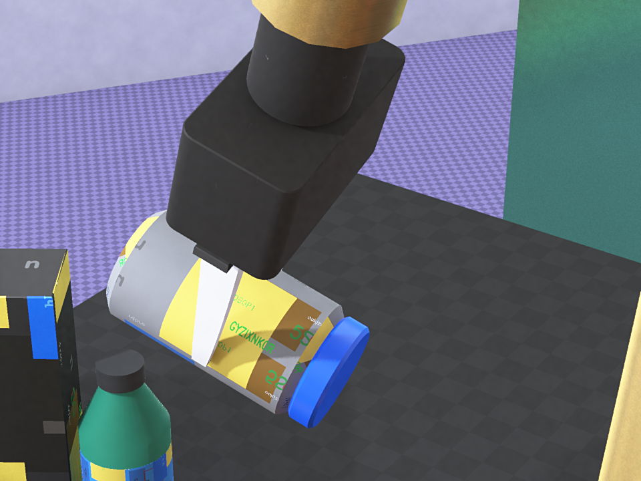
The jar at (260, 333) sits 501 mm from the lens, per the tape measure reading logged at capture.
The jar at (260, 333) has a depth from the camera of 501 mm.
